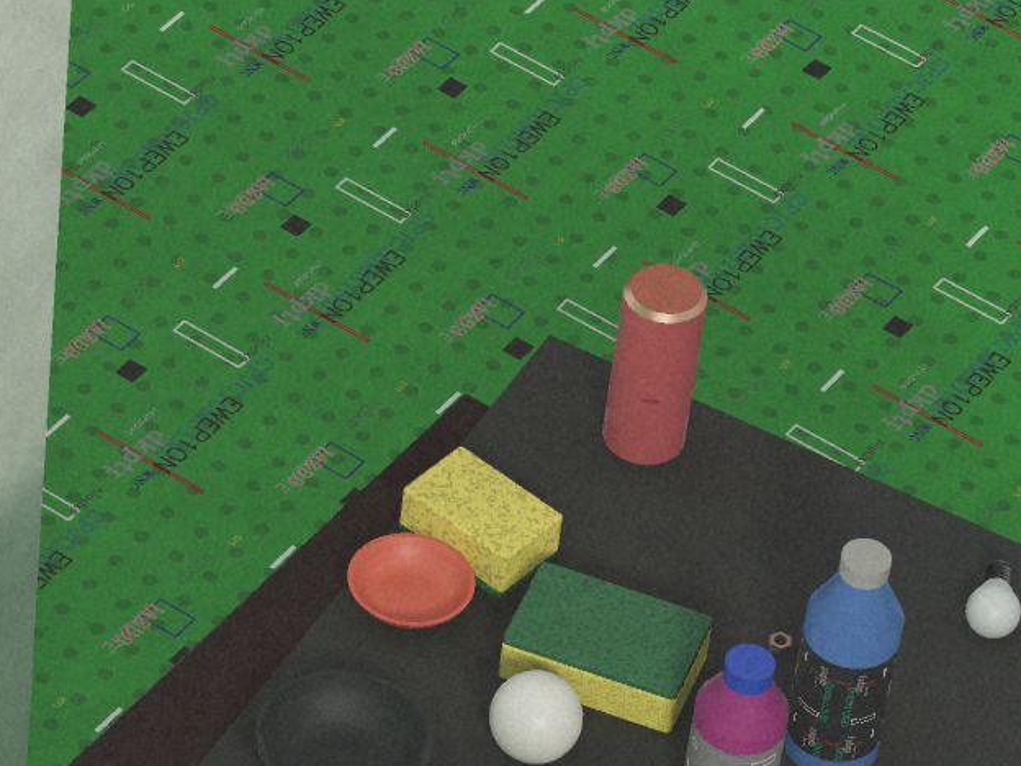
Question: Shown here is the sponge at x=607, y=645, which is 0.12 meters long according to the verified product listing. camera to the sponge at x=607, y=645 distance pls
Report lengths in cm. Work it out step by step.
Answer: Real size = 12.0 cm (your figure)
Edges: (514, 616), (695, 677)
Size in the image = √((695 - 514)² + (677 - 616)²) = 191 px
Focal length ≈ 6240 px
Distance = focal length · real size / size in the image = 6240 · 12.0 / 191 = 392.0 cm
